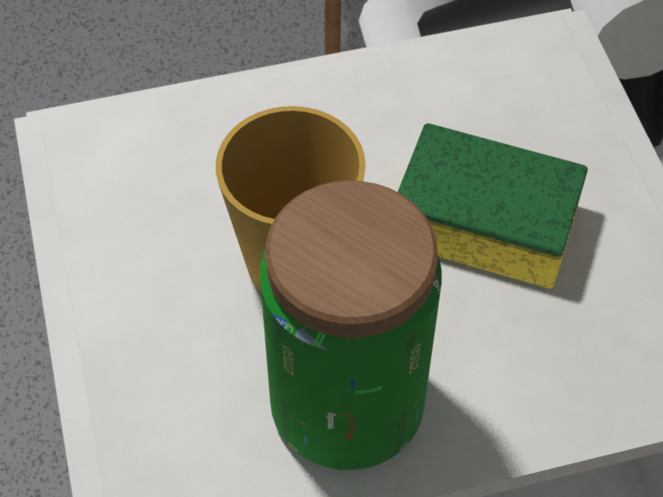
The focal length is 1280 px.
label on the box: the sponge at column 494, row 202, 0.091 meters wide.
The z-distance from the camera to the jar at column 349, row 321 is 0.507 meters.
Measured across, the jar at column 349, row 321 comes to 0.075 meters.
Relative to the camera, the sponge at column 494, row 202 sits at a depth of 0.667 meters.
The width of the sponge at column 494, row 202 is 0.091 meters.
